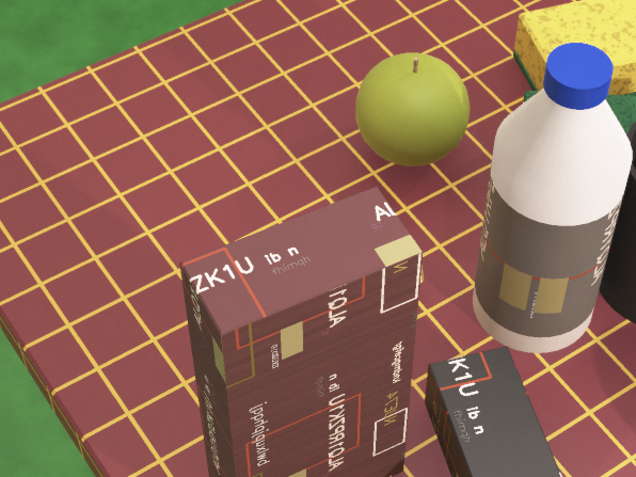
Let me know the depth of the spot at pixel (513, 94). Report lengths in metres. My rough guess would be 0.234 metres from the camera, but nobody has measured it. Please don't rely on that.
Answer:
Roughly 0.857 metres.
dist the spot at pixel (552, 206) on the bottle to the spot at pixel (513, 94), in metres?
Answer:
It comes to 0.229 metres.
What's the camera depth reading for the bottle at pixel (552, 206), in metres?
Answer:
I'd say 0.641 metres.
